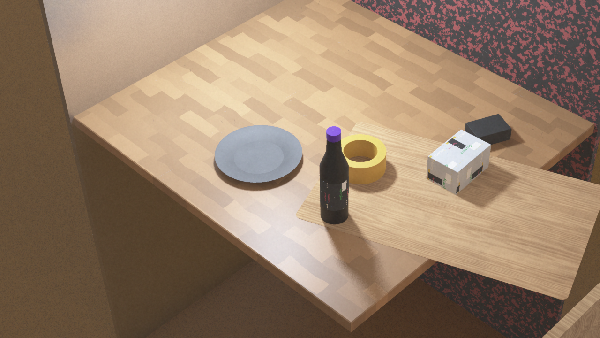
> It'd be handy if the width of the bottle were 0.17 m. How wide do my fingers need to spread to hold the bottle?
0.06 m
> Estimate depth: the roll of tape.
2.3 m
